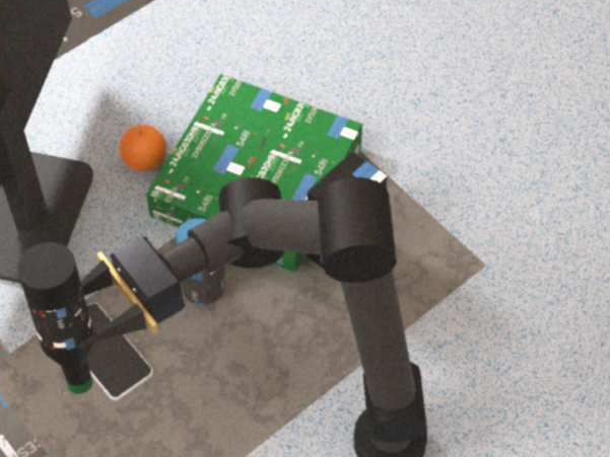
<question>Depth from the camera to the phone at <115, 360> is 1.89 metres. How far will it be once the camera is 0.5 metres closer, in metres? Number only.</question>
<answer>1.39</answer>
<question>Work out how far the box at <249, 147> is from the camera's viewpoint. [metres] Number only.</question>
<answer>2.02</answer>
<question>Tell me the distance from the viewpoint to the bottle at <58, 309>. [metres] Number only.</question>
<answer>1.43</answer>
